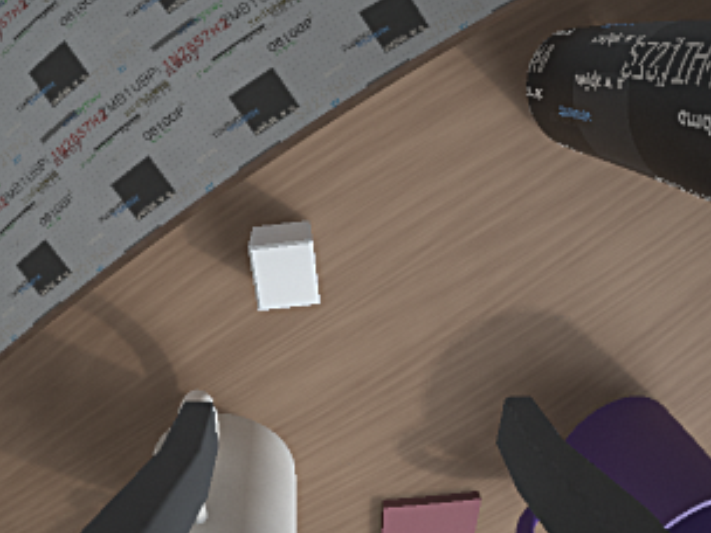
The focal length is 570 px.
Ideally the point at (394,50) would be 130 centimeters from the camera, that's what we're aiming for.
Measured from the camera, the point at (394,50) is 91 centimeters away.
